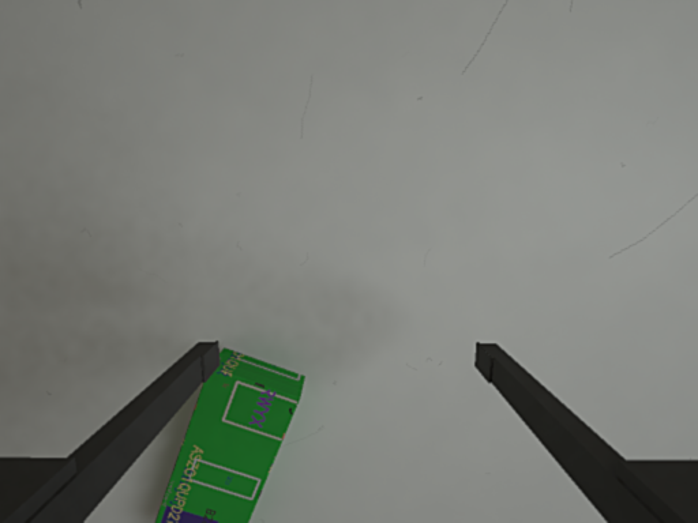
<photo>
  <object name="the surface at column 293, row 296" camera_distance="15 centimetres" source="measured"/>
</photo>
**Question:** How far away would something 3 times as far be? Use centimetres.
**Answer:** 45 centimetres.

